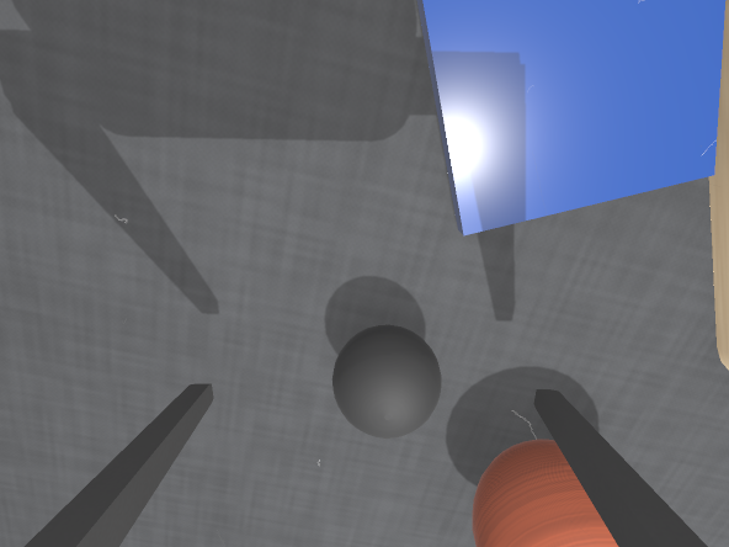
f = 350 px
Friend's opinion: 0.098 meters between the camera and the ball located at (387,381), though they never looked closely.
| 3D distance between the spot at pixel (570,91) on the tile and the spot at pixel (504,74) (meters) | 0.021 |
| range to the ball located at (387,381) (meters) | 0.11 |
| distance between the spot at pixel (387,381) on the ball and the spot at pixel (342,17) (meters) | 0.114 |
